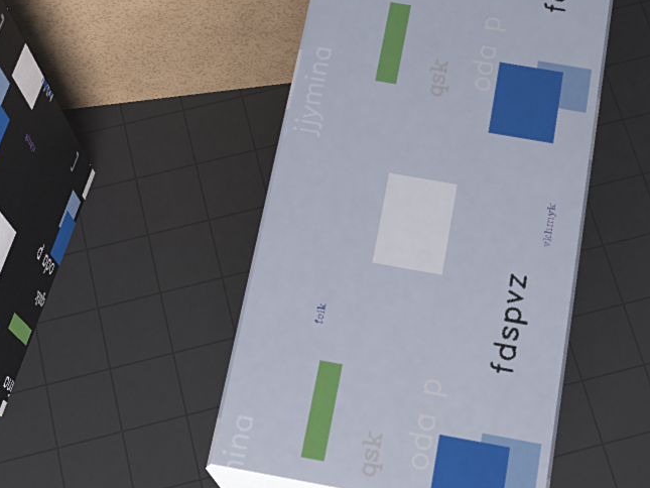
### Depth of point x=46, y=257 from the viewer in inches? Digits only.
18.1

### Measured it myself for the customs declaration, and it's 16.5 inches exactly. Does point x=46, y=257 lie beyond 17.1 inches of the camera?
no

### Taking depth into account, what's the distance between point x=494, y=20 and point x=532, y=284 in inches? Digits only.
2.1

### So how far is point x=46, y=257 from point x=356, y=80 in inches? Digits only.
8

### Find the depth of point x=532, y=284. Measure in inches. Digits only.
9.1

